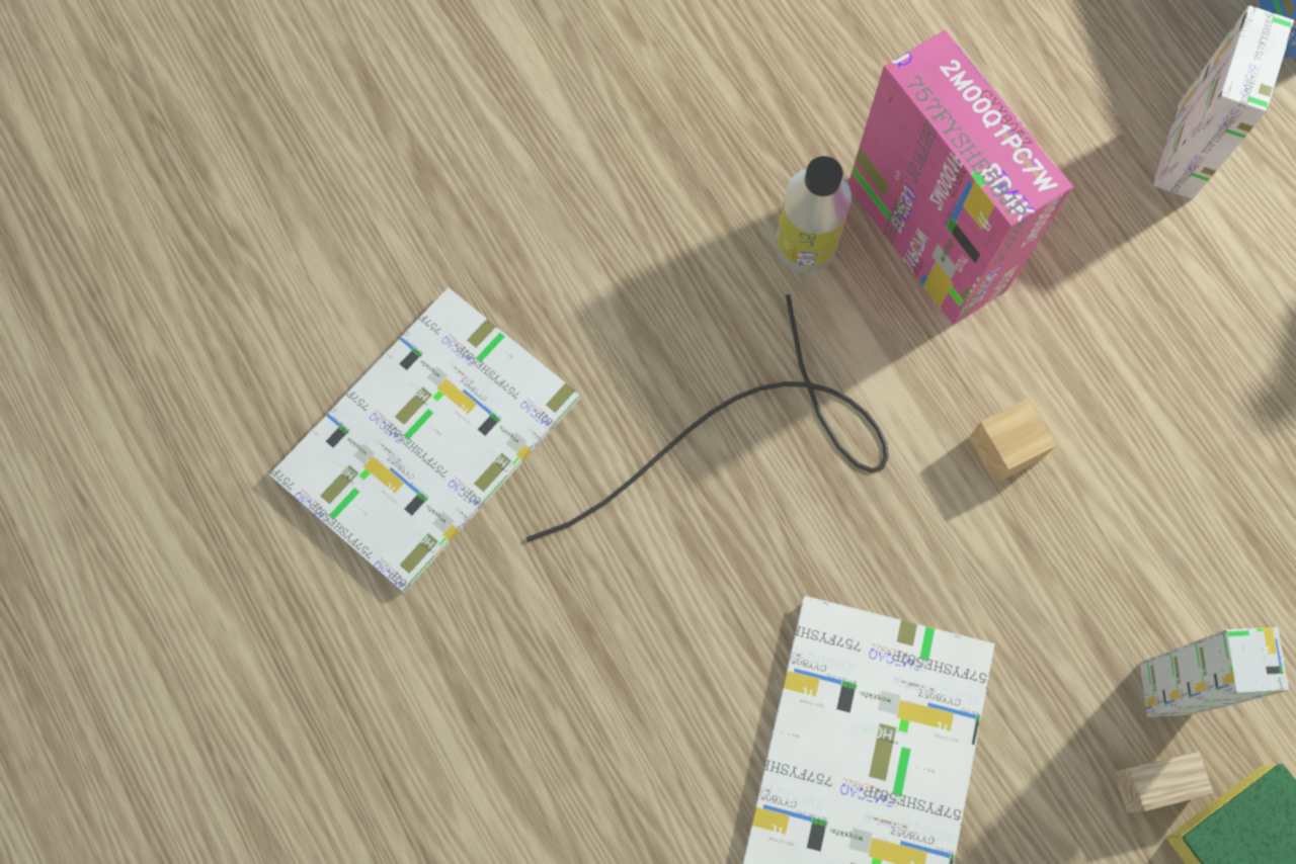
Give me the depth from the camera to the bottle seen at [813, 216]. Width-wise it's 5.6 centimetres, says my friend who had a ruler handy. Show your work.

Actual size = 5.6 cm (your figure)
Edges: (783, 206), (845, 222)
Apparent size = √((845 − 783)² + (222 − 206)²) = 64 px
Focal length ≈ 1410 px
Depth = focal length × actual size ÷ apparent size = 1410 × 5.6 ÷ 64 = 123.4 cm
